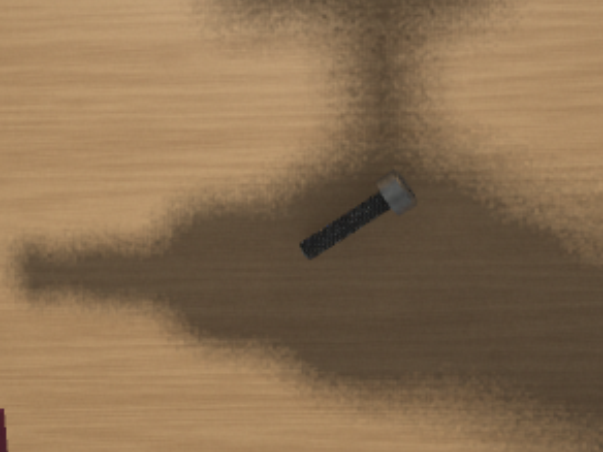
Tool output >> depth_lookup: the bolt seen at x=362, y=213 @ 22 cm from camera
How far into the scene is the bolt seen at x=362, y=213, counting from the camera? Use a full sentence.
The bolt seen at x=362, y=213 has a depth from the camera of 22 cm.
